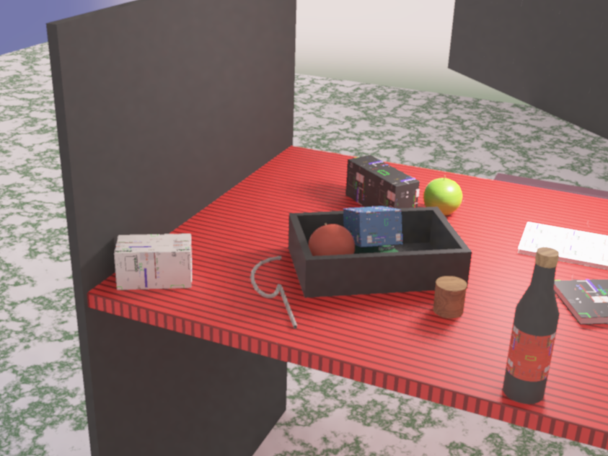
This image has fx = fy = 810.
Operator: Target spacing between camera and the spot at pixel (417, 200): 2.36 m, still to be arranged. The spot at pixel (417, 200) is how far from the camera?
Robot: 1.74 m.
